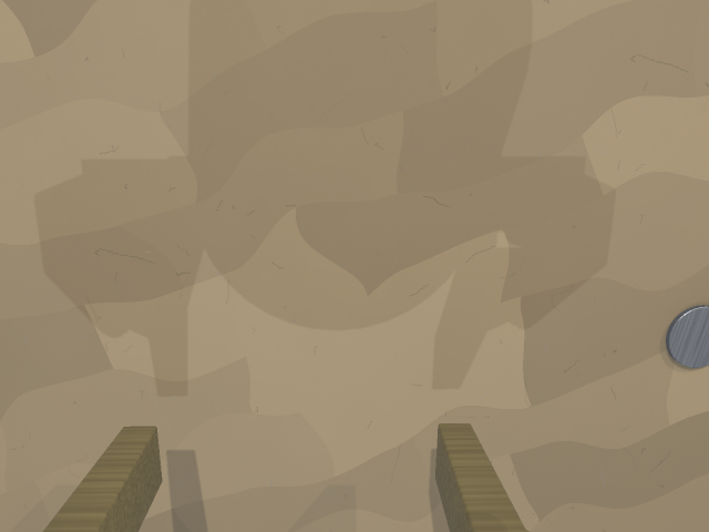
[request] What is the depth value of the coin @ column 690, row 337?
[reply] around 0.171 meters
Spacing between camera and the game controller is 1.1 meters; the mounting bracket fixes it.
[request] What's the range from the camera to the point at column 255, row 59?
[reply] around 0.146 meters
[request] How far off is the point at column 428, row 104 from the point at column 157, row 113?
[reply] around 0.075 meters
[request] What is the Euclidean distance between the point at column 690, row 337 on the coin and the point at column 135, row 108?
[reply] around 0.18 meters
